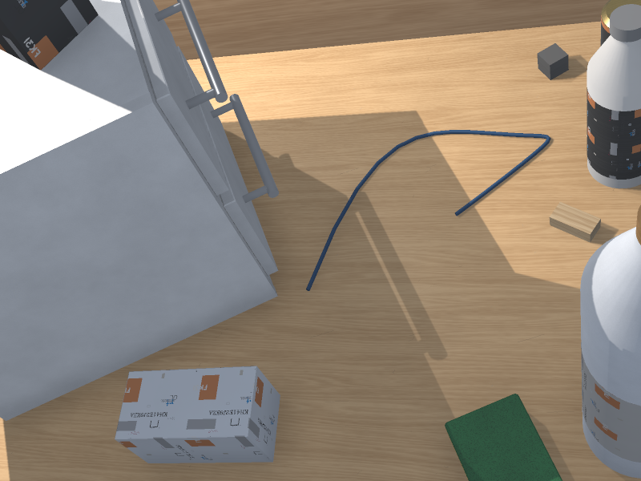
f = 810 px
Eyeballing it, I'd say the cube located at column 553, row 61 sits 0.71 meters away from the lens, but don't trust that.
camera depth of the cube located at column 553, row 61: 0.873 meters.
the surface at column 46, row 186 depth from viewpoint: 0.621 meters.
